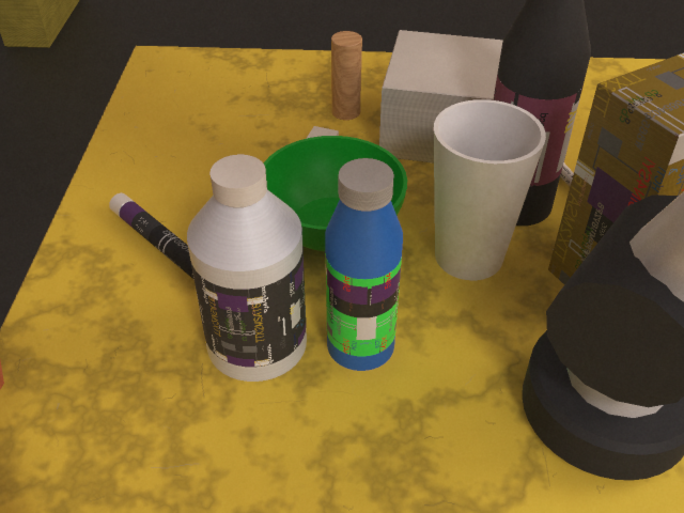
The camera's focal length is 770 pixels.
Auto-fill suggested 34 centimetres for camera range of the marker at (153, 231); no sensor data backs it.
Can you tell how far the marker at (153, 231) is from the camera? The range from the camera to the marker at (153, 231) is 57.6 centimetres.
